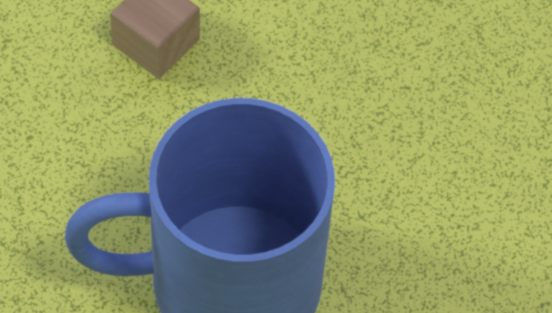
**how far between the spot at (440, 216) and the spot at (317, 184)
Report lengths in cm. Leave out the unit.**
9.3

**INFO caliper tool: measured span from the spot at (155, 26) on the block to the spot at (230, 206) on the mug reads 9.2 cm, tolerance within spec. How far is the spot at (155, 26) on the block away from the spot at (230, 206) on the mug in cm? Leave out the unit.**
9.2

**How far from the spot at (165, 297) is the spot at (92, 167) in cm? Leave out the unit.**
8.9

